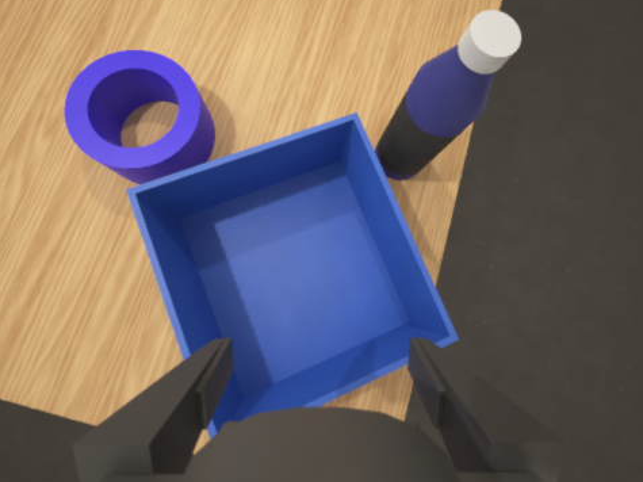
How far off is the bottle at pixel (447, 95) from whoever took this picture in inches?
7.5

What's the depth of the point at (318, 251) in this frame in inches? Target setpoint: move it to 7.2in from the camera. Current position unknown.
11.5

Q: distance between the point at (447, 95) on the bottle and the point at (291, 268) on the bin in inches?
7.7

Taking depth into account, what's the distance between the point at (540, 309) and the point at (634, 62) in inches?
52.4

